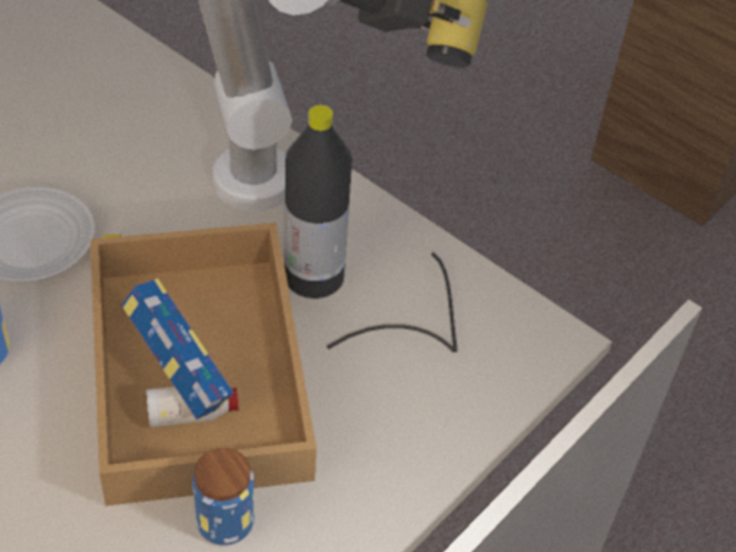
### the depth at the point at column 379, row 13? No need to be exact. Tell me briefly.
Roughly 1.7 metres from the viewpoint.

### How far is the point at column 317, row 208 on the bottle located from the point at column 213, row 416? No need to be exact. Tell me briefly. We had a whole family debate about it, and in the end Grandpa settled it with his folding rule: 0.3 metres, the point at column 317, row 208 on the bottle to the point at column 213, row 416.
I'll go with the given 0.3 metres.

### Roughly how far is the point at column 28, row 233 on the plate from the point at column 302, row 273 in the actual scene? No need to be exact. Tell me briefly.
It comes to 0.4 metres.

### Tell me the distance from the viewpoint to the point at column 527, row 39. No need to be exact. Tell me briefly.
The depth is 3.5 metres.

